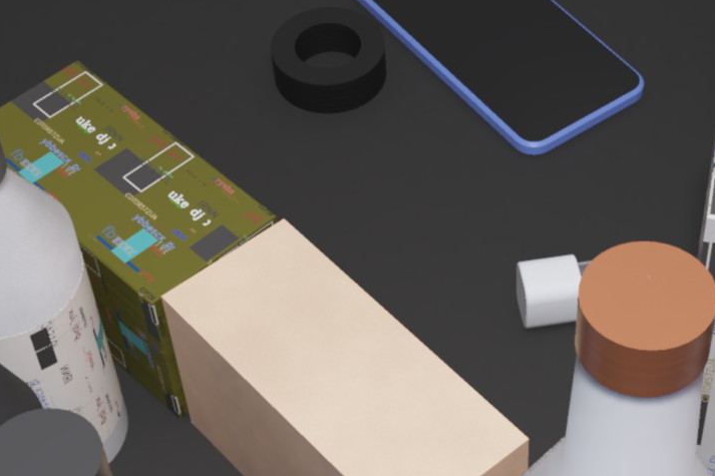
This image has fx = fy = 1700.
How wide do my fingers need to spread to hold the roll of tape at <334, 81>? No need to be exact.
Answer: It measures about 5 cm.
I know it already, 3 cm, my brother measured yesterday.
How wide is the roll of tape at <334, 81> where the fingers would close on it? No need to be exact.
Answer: 3 cm, as you mentioned.
